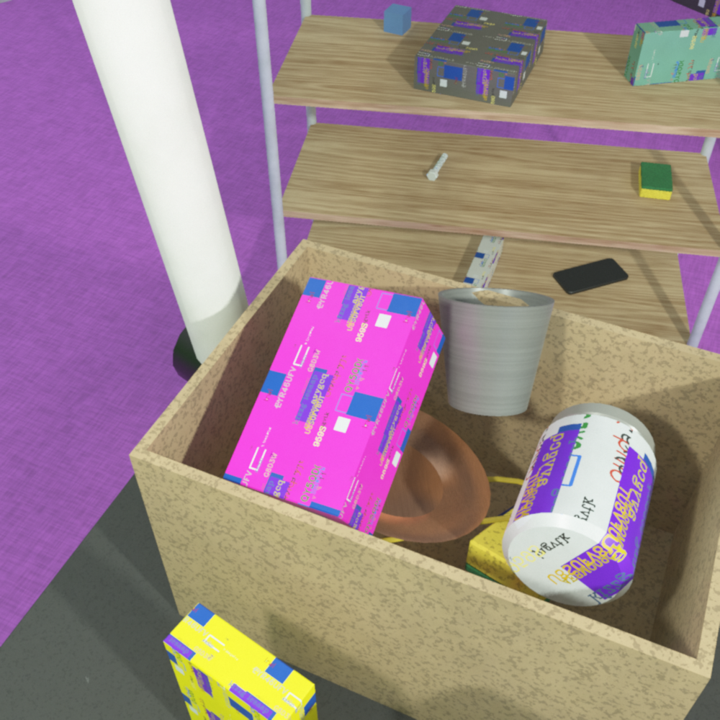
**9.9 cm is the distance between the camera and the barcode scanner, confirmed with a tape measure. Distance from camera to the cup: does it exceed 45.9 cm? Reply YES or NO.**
YES

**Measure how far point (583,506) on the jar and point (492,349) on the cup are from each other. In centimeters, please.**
Just about 13.5 cm.

